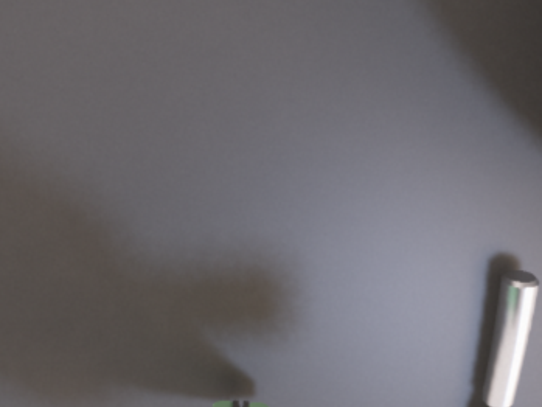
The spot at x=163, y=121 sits 9.8 cm from the camera.
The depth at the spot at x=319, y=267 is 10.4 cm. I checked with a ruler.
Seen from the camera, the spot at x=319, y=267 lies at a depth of 10.4 cm.
